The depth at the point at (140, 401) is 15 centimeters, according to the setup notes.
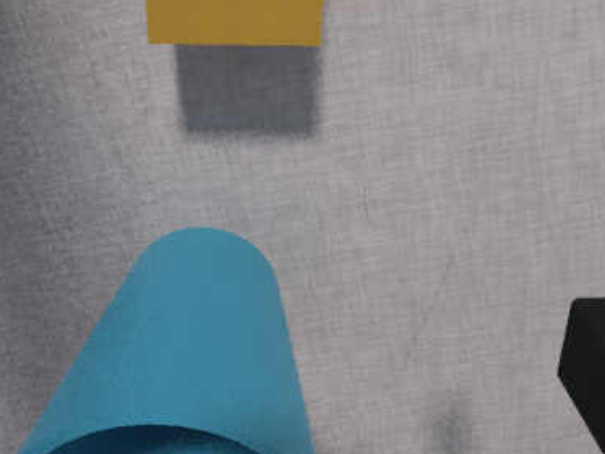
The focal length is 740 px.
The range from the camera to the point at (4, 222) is 24.4 centimeters.
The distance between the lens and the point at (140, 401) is 15 centimeters.
